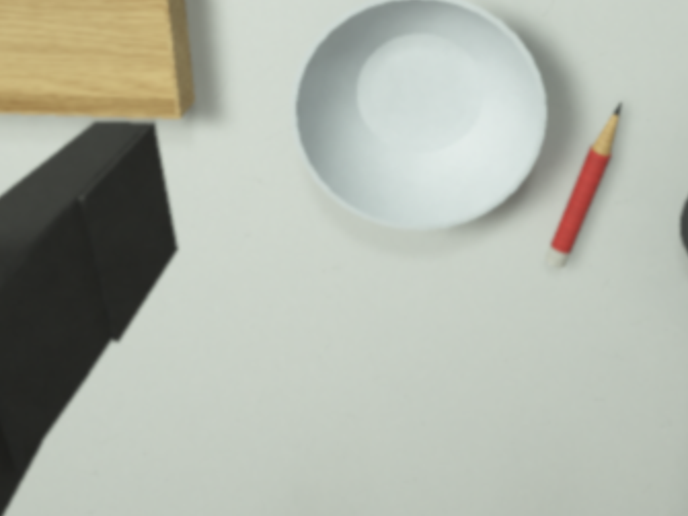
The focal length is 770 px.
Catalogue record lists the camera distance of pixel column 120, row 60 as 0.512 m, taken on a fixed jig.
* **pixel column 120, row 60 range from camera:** 0.512 m
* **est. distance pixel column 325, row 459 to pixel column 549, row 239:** 0.273 m
